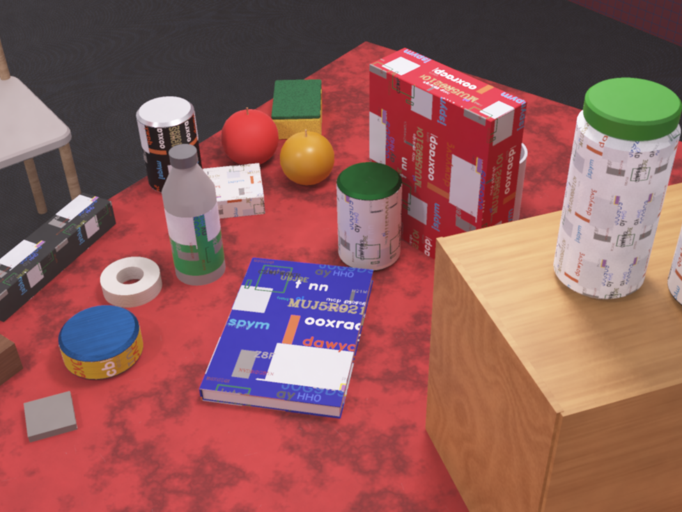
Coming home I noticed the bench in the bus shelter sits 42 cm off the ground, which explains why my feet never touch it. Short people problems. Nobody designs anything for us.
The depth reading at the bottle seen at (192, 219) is 99.7 cm.
